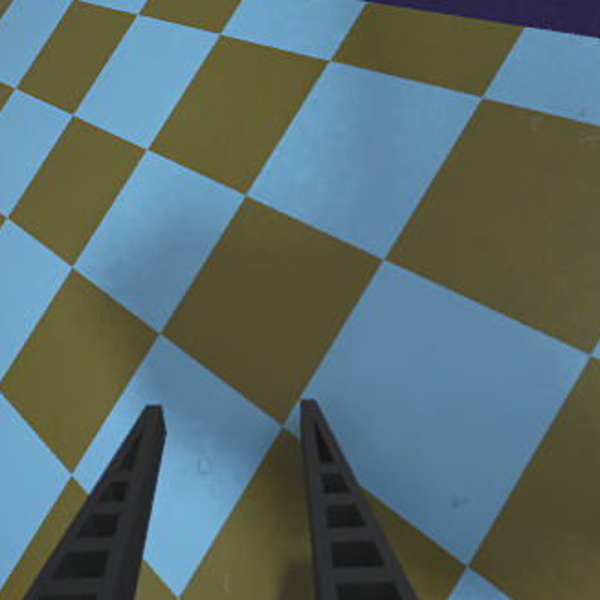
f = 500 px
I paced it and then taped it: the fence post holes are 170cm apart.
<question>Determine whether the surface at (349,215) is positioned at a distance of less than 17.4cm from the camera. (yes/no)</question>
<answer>yes</answer>
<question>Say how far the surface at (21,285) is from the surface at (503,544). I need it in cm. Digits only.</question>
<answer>18</answer>
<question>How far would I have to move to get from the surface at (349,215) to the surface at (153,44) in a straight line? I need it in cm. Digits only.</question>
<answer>12.3</answer>
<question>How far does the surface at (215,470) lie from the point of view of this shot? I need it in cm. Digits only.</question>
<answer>13.5</answer>
